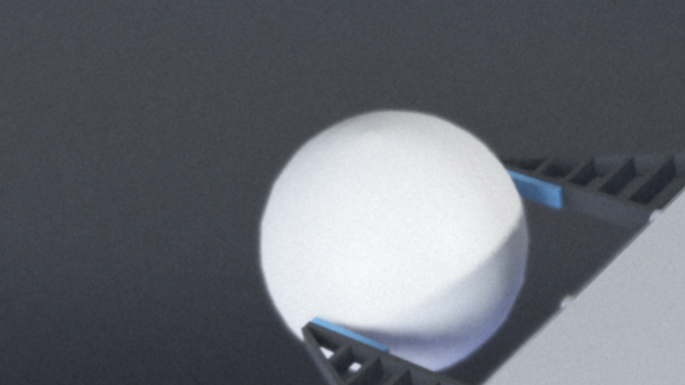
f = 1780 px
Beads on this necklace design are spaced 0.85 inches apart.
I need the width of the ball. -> 2.5 inches
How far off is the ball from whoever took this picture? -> 16.3 inches
